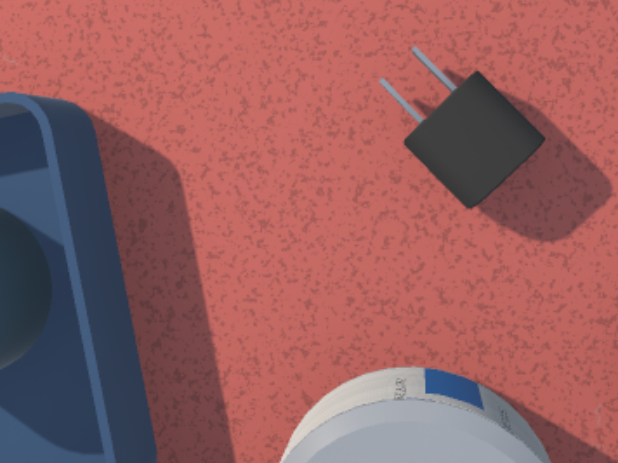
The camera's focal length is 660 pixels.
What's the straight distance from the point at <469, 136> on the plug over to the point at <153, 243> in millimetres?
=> About 105 mm
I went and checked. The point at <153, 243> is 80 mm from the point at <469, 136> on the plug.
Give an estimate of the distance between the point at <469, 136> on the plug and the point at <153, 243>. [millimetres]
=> 80 mm
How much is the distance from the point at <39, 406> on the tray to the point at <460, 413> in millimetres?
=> About 104 mm
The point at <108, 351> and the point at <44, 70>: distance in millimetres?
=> About 70 mm
